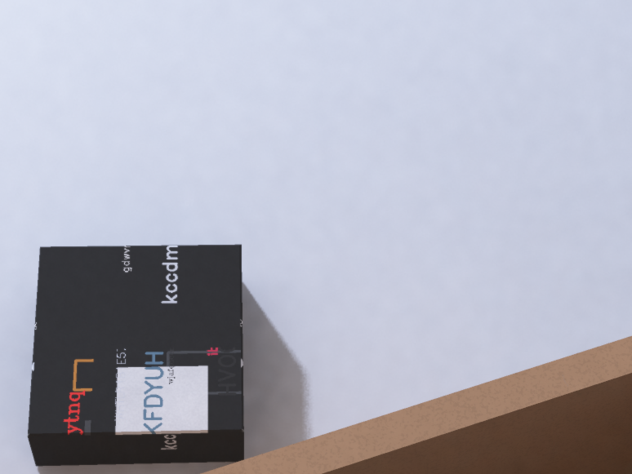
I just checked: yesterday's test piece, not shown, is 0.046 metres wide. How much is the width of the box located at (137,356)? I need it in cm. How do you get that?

Depth: about 59.9 cm
Edges: (32, 356), (242, 353)
Size in pixels = sqrt((242 - 32)^2 + (356 - 353)^2) = 210 px
Focal length: about 1570 px
True size = depth * size in pixels / focal length = 59.9 * 210 / 1570 = 8.0 cm
